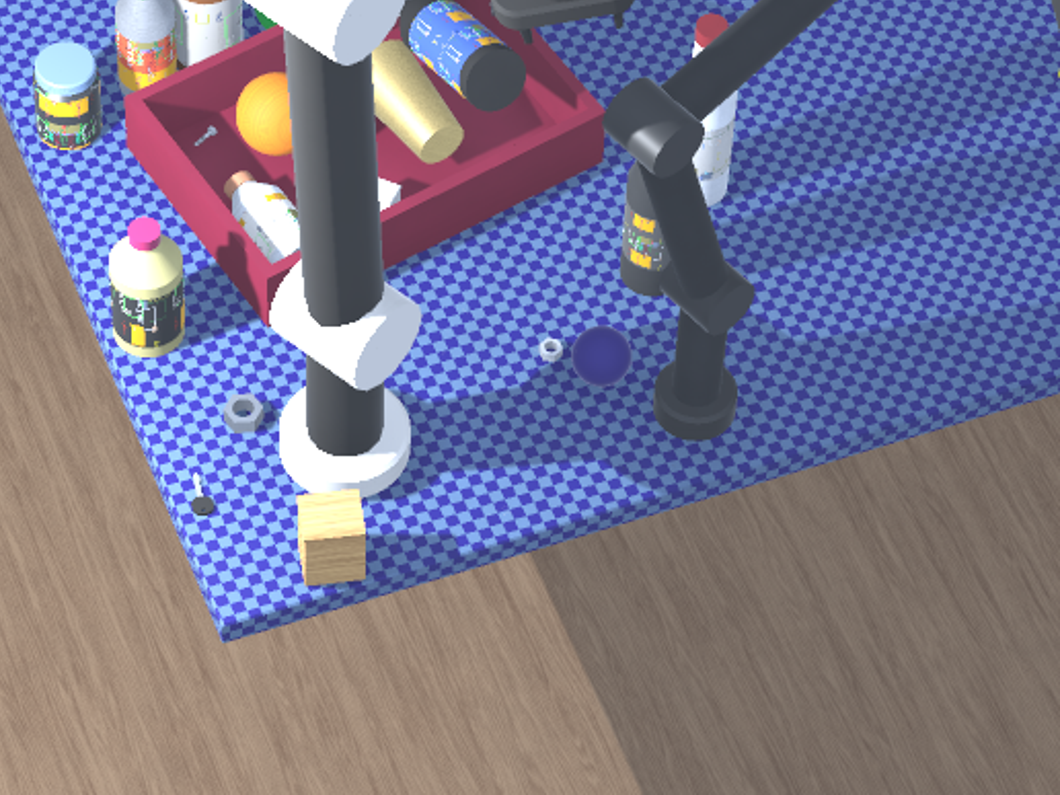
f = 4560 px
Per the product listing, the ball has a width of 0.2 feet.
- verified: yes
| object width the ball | 0.2 feet |
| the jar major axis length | 0.4 feet |
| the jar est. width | 0.2 feet |
